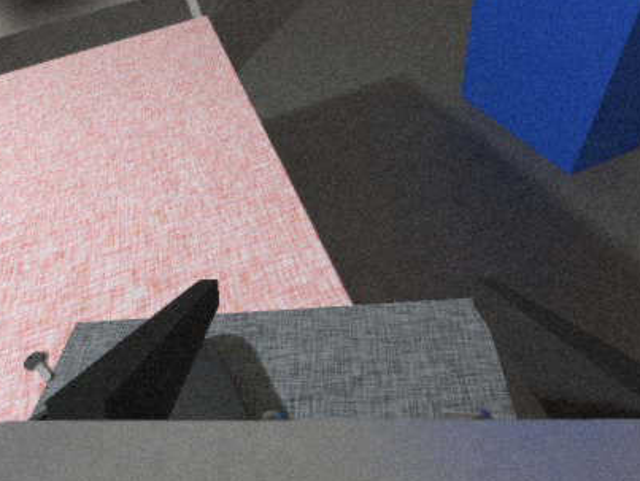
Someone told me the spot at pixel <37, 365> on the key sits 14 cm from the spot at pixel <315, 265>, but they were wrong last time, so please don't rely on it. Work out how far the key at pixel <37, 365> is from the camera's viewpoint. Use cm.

In camera coordinates, the key at pixel <37, 365> has a depth of 40.3 centimetres.

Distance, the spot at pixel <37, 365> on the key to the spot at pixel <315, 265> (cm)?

A string stretched from the spot at pixel <37, 365> on the key to the spot at pixel <315, 265> would measure 30.4 centimetres.

